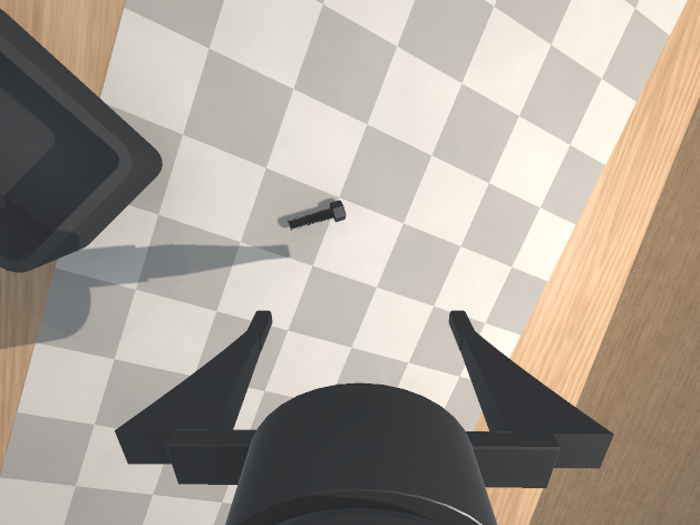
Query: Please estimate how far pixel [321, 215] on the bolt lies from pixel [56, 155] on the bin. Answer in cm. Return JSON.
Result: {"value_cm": 16.1}
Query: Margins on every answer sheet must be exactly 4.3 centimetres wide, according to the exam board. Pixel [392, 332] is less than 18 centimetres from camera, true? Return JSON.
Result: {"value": false}
